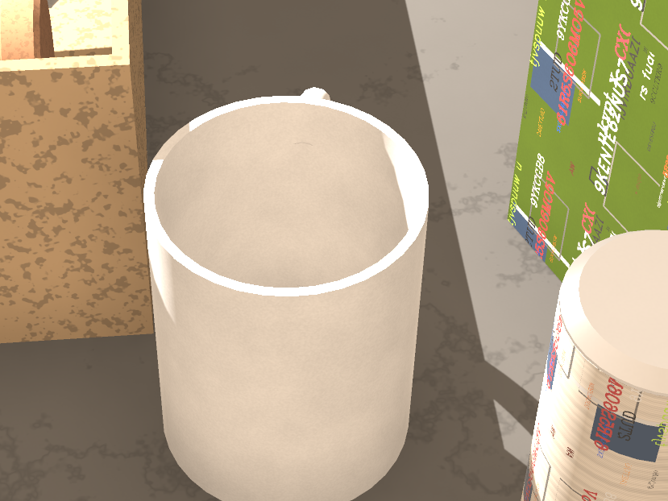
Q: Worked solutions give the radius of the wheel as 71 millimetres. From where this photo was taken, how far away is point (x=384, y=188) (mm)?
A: 487 millimetres, roughly.
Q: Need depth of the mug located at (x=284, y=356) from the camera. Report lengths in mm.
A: About 446 millimetres from the camera.
